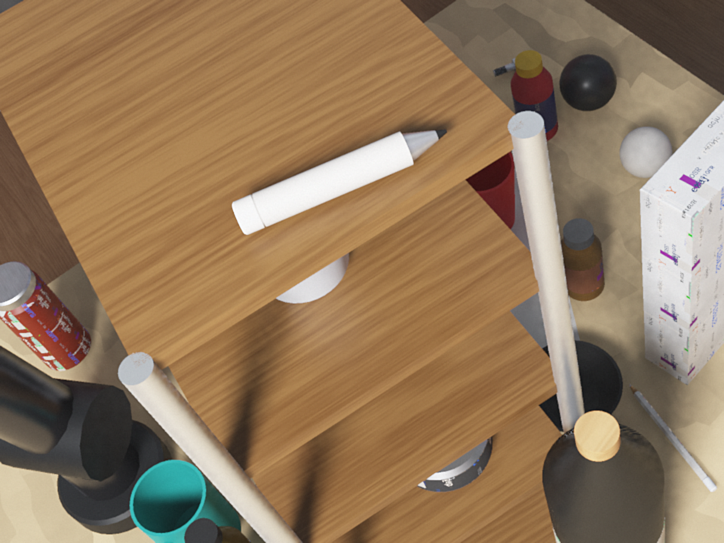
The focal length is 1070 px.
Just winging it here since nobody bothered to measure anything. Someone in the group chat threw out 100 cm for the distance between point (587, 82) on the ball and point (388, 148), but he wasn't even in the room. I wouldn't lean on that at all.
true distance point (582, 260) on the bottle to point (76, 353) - 57.9 cm
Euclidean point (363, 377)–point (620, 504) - 23 cm
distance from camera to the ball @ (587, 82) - 122.4 cm
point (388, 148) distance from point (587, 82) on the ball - 74.9 cm
